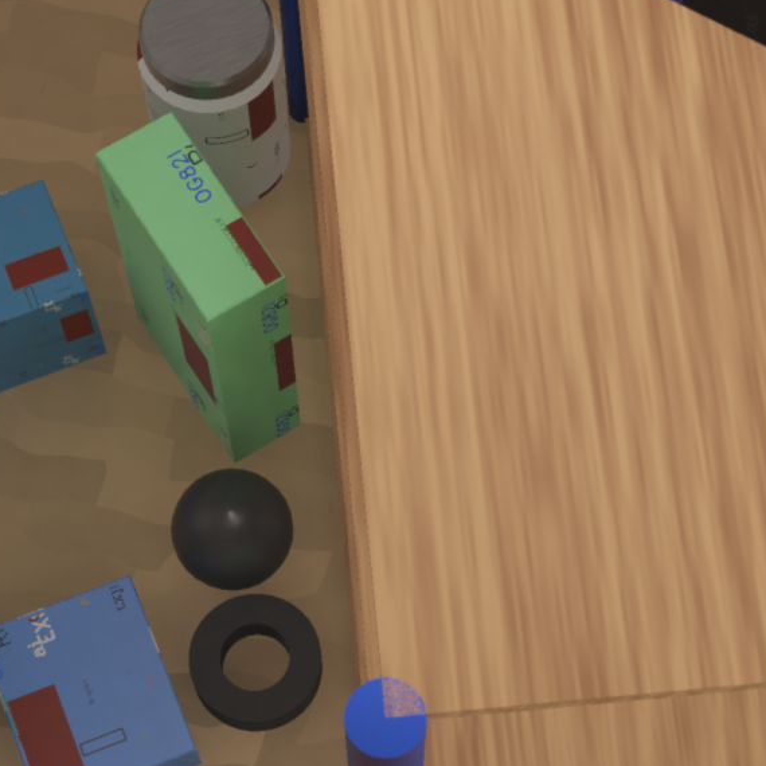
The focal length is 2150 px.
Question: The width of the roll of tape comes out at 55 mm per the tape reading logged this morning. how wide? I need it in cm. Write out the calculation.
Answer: Physical size ≈ 5.5 cm (as stated)
So the width is 5.5 cm.
